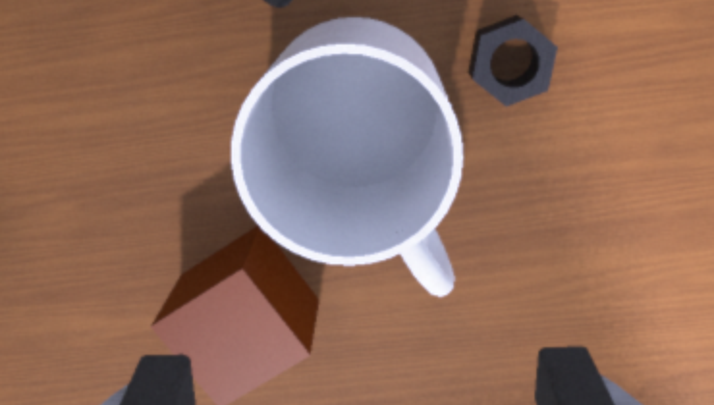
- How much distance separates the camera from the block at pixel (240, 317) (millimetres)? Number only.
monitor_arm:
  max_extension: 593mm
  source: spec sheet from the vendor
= 304
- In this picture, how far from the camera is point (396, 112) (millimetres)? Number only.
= 316
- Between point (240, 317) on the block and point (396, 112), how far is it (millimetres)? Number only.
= 110
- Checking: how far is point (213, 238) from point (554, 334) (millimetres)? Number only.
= 172
